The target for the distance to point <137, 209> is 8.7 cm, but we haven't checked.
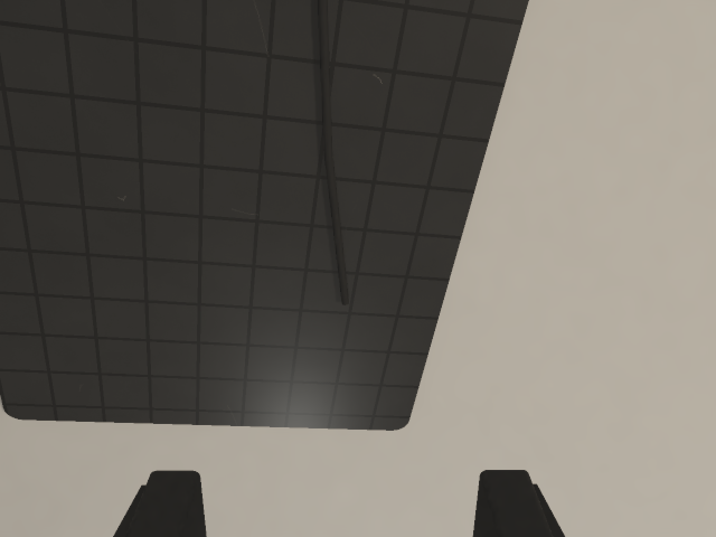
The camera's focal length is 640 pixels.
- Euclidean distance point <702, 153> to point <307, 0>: 25.2 cm
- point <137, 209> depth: 37.1 cm
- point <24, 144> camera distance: 34.3 cm
